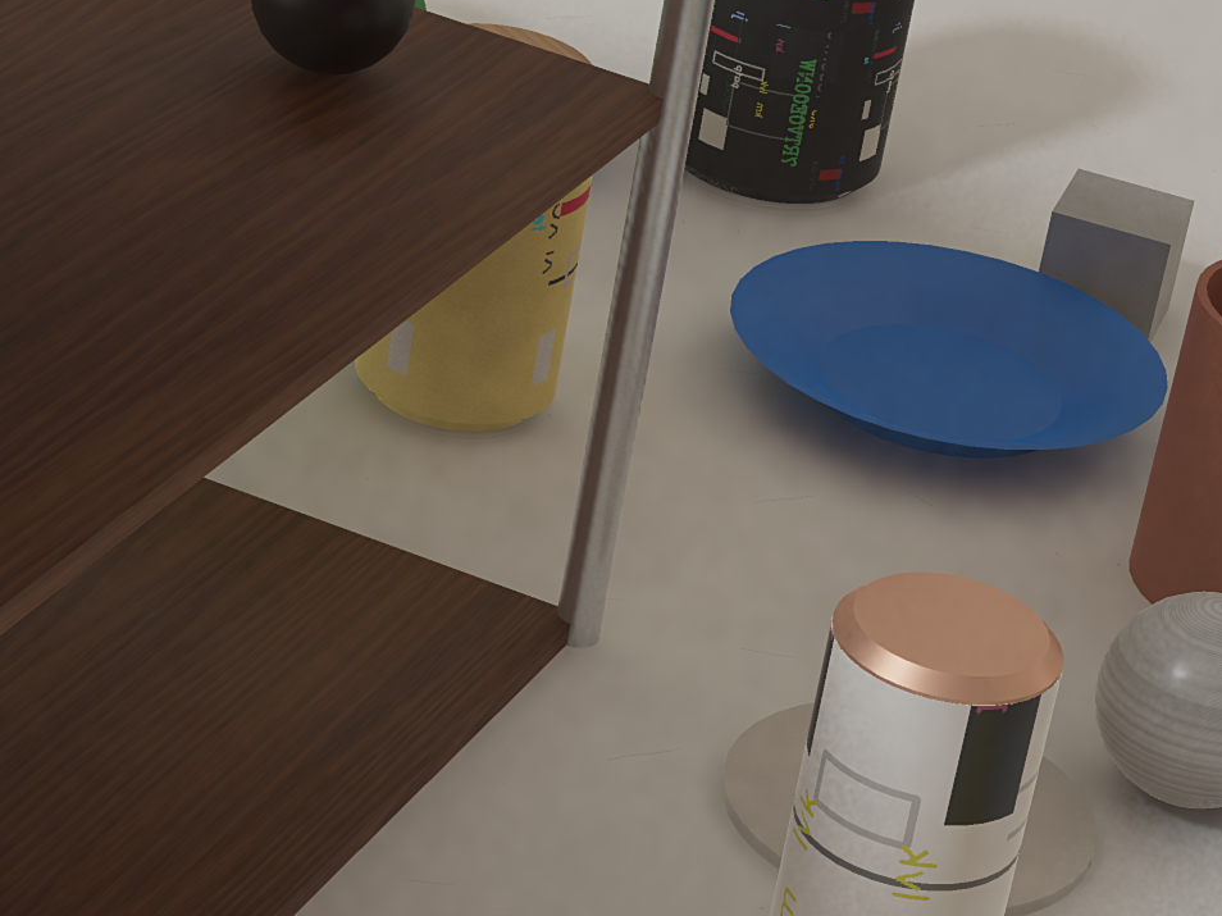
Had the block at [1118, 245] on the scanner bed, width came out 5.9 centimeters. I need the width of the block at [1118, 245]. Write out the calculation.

Physical size = 5.9 cm (as stated)
No estimate is needed, so the answer is 5.9 cm.
